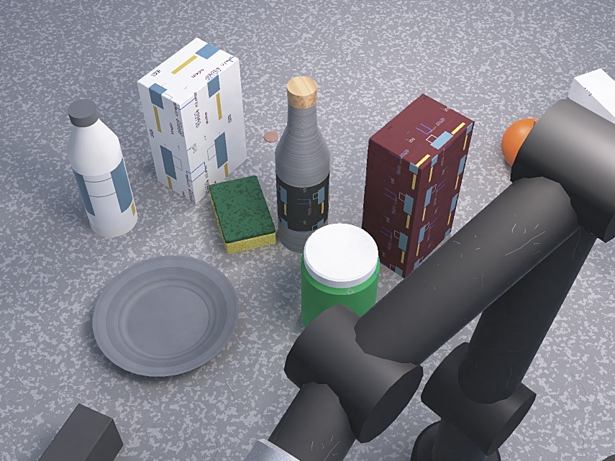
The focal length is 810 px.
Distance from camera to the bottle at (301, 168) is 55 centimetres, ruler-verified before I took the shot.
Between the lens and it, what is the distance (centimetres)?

55 centimetres

